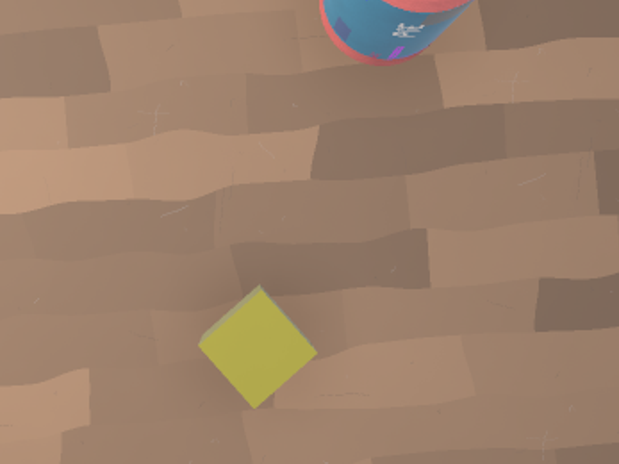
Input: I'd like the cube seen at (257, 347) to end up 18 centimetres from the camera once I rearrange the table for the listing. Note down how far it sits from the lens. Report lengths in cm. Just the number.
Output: 34.7
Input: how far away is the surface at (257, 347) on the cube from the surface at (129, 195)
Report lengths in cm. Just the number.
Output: 10.4
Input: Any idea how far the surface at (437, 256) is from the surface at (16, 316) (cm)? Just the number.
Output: 21.8
